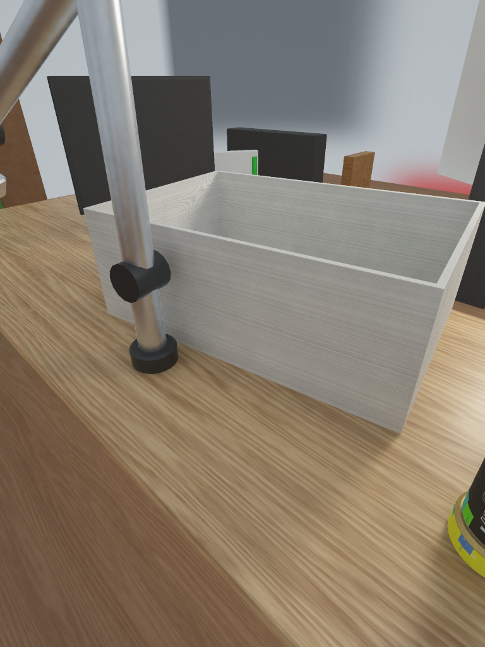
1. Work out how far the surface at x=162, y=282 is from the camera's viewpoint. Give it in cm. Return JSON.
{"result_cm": 57.9}
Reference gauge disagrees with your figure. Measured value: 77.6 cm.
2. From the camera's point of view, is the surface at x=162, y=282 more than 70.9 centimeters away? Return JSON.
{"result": true}
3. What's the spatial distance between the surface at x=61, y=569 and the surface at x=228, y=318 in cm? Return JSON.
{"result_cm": 129.9}
